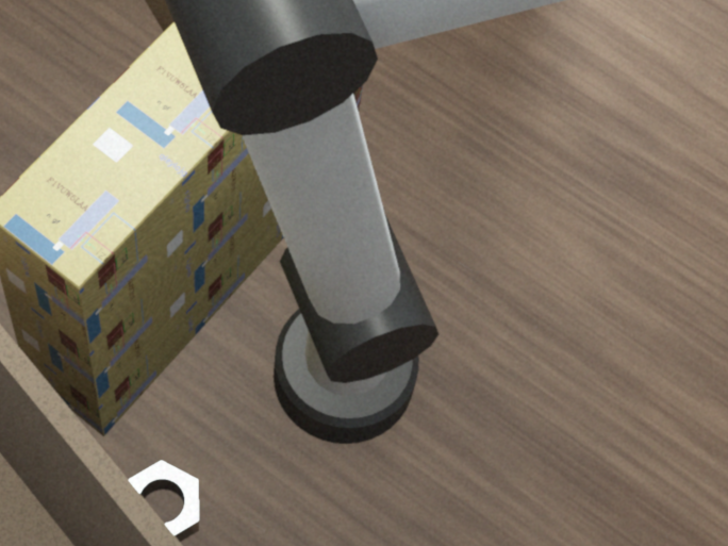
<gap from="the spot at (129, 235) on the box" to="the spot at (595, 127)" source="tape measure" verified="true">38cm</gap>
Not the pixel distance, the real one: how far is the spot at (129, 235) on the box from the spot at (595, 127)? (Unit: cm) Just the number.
38

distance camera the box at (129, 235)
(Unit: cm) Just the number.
82

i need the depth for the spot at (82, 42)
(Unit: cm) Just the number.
109

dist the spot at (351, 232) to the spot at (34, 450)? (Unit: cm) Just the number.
20

